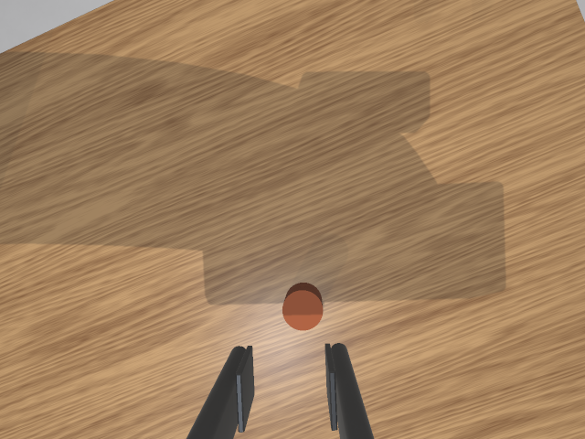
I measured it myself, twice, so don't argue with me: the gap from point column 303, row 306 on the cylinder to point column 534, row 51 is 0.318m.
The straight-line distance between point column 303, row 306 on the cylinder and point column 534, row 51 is 0.318m.
